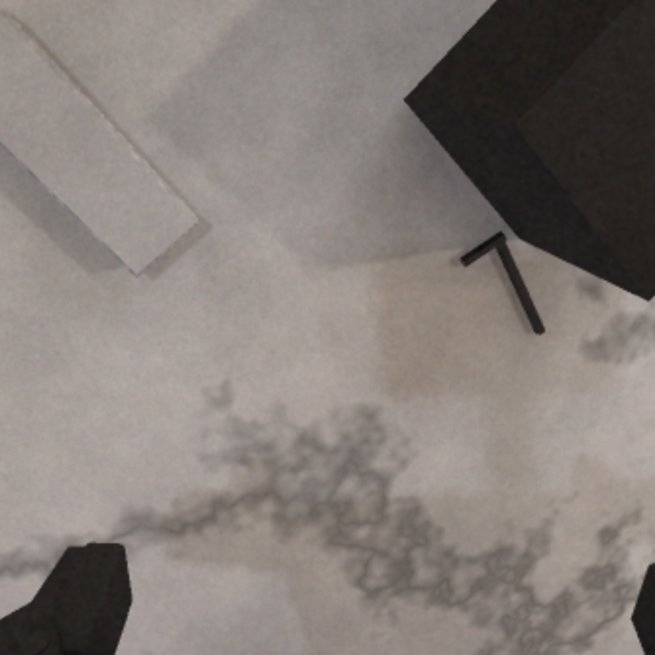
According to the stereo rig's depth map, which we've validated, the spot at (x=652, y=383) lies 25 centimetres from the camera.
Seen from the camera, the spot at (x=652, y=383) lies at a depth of 25 centimetres.
